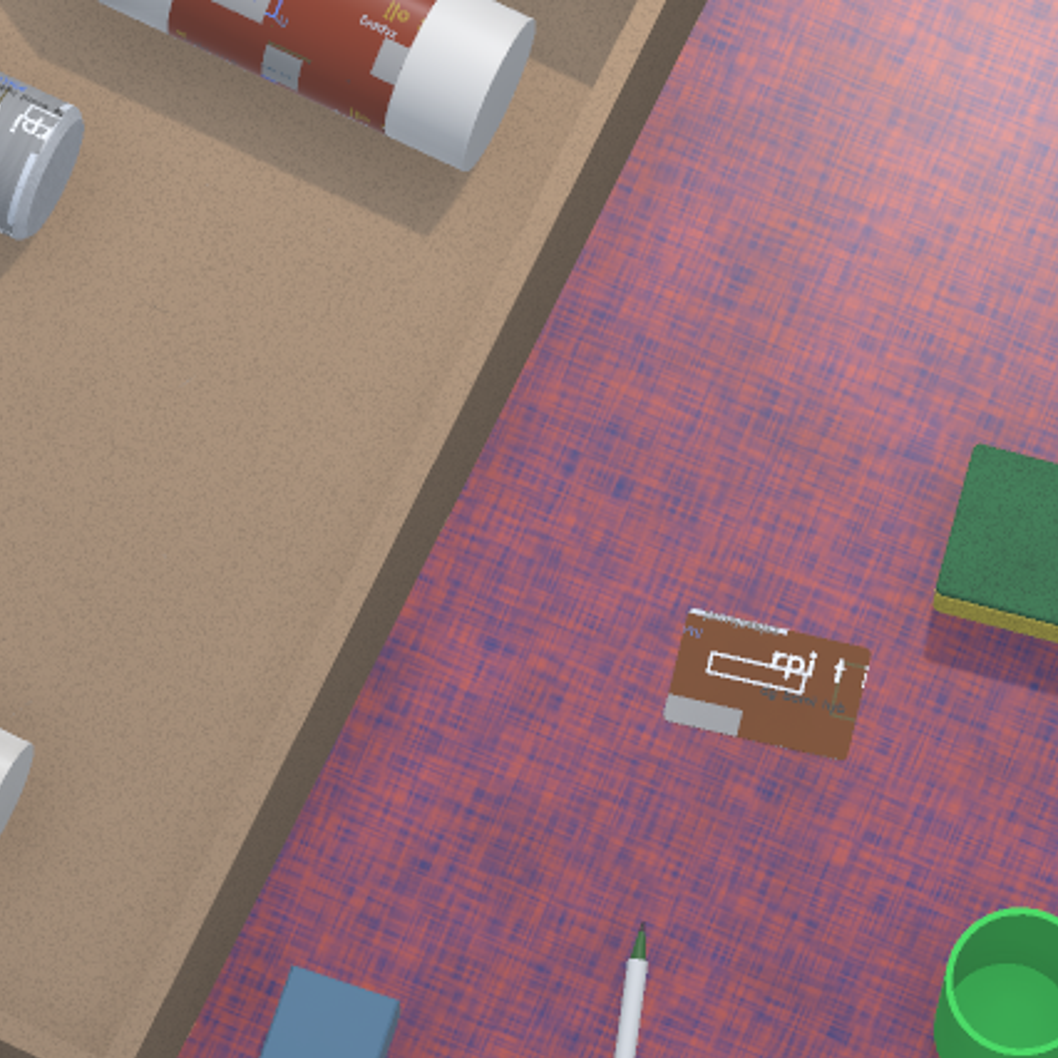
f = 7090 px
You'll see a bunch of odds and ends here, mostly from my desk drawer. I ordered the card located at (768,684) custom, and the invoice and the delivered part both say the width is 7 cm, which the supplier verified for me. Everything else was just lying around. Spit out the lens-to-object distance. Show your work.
Physical size = 7.0 cm (from the question)
Opposite edges: (755, 738), (779, 629)
Size in the image = sqrt((779 - 755)^2 + (738 - 629)^2) = 112 px
Depth = focal length * physical size / size in the image = 7090 * 7.0 / 112 = 443.1 cm
